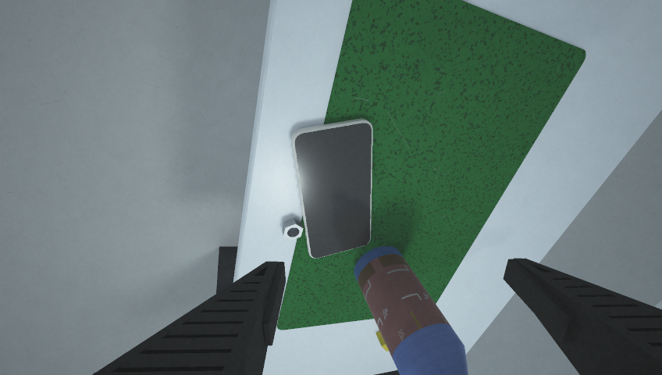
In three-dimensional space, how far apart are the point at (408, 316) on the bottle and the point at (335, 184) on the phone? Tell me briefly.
Straight line: 0.151 m.
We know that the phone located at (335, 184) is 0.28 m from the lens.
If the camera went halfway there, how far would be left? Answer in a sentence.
That comes to 0.14 m.
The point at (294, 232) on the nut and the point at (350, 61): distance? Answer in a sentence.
It comes to 0.179 m.
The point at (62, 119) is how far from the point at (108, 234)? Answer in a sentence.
It comes to 0.375 m.
